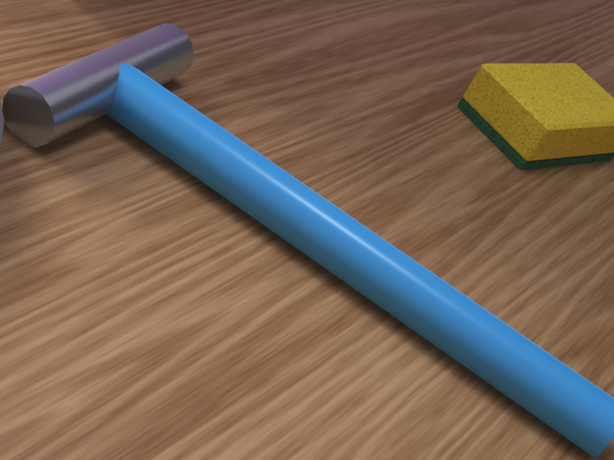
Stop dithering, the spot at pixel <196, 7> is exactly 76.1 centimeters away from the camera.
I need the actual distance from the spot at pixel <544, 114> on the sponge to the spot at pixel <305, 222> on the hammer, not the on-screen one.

26.5 centimeters.

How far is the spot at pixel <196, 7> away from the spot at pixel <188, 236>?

25.3 centimeters.

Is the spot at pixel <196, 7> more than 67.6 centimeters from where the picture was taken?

Yep.

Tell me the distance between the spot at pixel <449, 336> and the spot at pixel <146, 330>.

15.9 centimeters.

